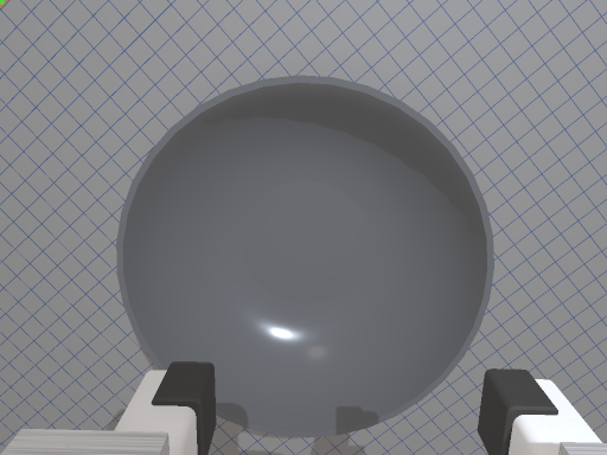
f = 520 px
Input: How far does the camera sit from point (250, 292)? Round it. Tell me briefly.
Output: Looks like 0.29 metres.
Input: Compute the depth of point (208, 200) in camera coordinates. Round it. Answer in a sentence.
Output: Point (208, 200) sits about 0.27 metres away.
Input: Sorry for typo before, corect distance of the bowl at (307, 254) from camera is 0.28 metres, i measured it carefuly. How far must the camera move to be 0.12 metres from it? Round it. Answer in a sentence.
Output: That would be 0.16 metres.
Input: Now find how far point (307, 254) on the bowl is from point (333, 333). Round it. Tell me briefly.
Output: 0.05 metres
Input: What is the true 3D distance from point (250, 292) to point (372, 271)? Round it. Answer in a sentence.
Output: I get 0.07 metres.
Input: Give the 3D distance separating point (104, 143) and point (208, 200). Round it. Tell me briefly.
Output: Straight line: 0.06 metres.
